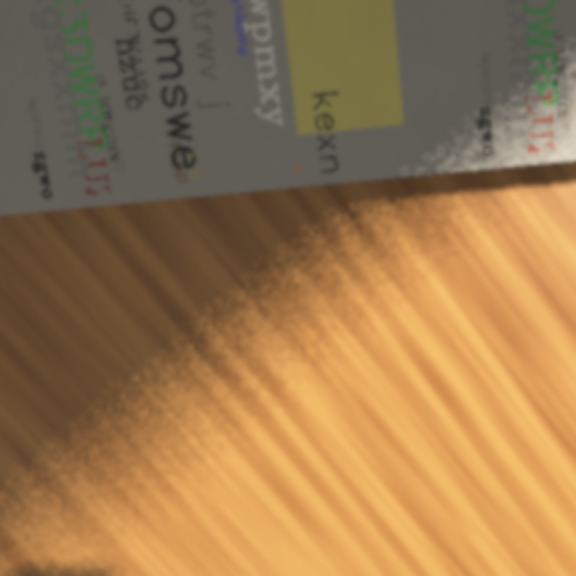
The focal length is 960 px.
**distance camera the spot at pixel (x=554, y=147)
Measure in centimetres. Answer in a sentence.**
The z-distance from the camera to the spot at pixel (x=554, y=147) is 22 cm.

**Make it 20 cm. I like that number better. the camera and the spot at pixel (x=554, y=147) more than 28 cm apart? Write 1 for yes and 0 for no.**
0

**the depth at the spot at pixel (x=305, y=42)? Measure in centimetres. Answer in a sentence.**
In camera coordinates, the spot at pixel (x=305, y=42) has a depth of 22 cm.

